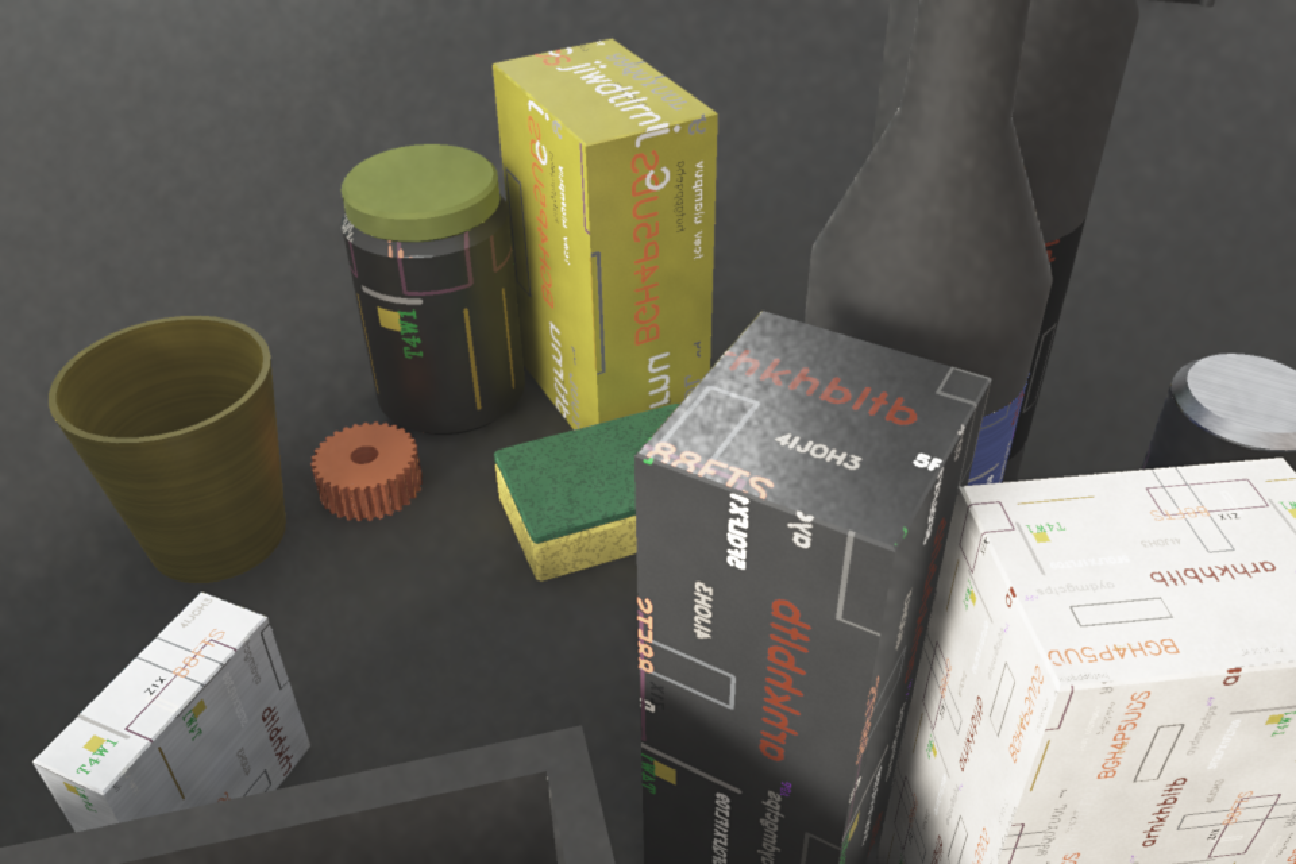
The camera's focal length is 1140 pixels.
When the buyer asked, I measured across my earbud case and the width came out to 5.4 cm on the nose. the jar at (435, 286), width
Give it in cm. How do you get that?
Distance from the camera ≈ 55.1 cm
Edge pixels: (357, 297), (515, 281)
Size in pixels = √((515 - 357)² + (297 - 281)²) = 159 px
Actual size = distance from the camera × size in pixels / focal length = 55.1 × 159 / 1140 = 7.7 cm
